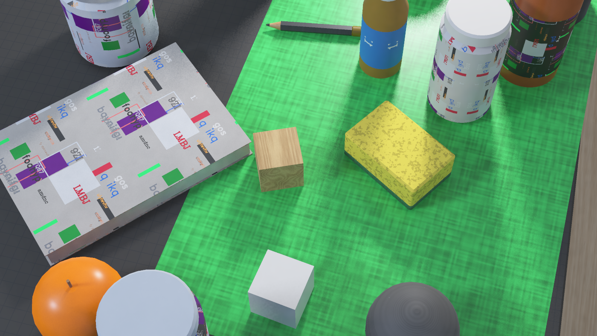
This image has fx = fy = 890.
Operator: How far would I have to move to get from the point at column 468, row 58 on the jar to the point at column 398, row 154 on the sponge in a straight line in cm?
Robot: 10.4 cm
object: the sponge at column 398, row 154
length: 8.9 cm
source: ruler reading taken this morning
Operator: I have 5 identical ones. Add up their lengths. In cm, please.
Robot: 44.5 cm
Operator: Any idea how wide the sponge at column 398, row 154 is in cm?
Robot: 6.2 cm
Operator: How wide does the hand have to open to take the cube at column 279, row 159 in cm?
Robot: 3.9 cm
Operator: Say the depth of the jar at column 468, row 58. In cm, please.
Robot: 74.7 cm
